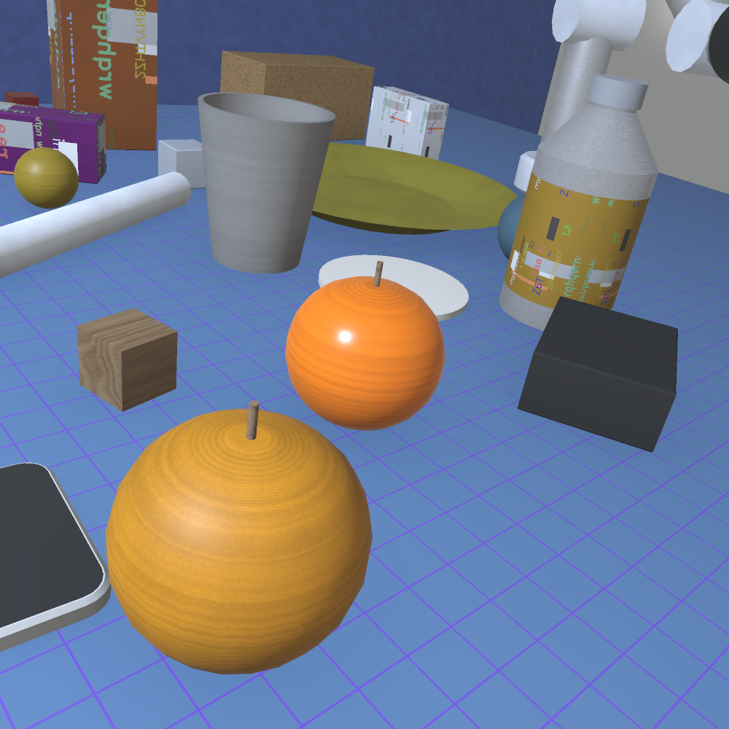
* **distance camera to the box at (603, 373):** 323mm
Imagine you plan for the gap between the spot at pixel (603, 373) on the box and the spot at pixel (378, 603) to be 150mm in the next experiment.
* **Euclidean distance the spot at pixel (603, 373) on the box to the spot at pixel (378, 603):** 157mm
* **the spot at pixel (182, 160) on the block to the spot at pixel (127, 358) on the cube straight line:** 318mm
